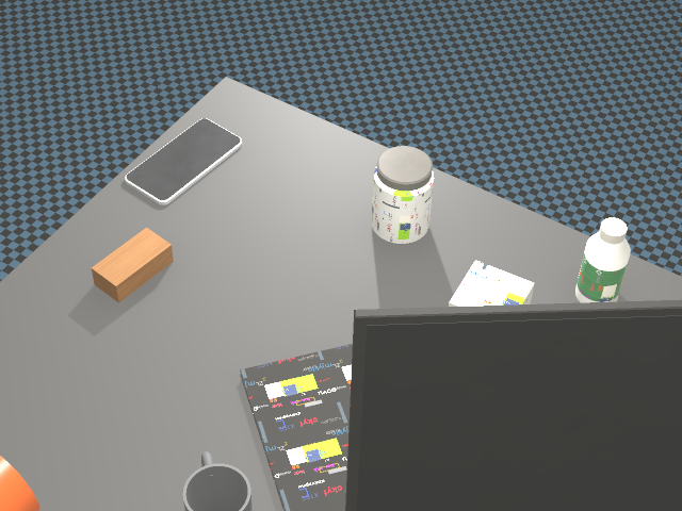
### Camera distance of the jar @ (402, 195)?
Roughly 1516 mm

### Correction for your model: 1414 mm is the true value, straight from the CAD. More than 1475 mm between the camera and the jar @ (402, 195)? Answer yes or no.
No

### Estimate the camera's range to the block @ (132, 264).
Roughly 1410 mm

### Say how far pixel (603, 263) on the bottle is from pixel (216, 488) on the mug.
Roughly 484 mm

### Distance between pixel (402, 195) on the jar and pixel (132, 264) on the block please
Roughly 312 mm

